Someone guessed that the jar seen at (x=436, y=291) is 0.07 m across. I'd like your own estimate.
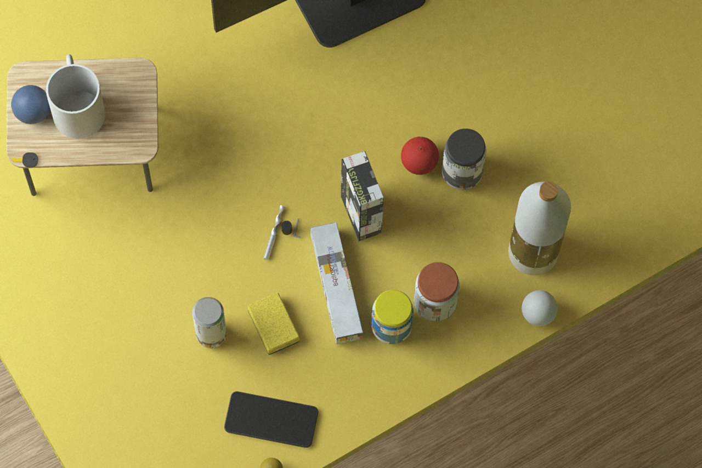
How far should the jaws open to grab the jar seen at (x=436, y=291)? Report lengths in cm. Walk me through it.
Depth ~ 411.4 cm
Edges: (415, 288), (458, 295)
Span in the image = sqrt((458 - 415)**2 + (295 - 288)**2) = 44 px
Focal length ~ 2420 px
Actual span = depth * span in the image / focal length = 411.4 * 44 / 2420 = 7.5 cm
